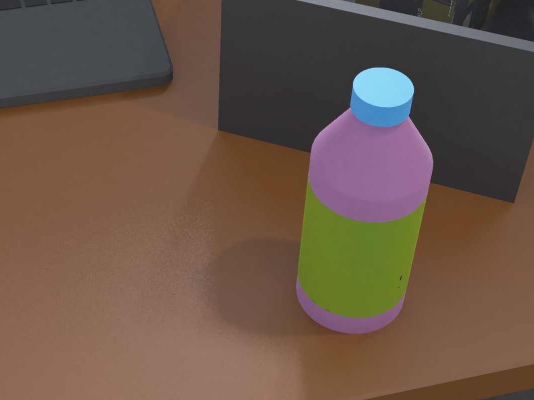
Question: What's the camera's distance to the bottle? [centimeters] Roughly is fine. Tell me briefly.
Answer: Somewhere near 58 cm.

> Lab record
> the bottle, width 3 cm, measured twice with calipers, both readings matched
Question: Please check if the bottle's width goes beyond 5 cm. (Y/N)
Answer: N

